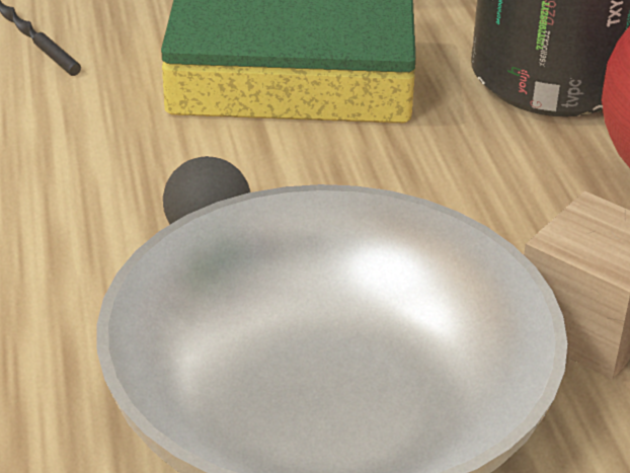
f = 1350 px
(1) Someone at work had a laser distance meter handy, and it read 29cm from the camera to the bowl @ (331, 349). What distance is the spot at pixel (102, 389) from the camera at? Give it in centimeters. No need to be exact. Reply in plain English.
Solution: Depth: 28cm.
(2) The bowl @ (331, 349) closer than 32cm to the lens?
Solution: yes
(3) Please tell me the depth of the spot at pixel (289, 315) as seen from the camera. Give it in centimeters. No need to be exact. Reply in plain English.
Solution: 30cm.
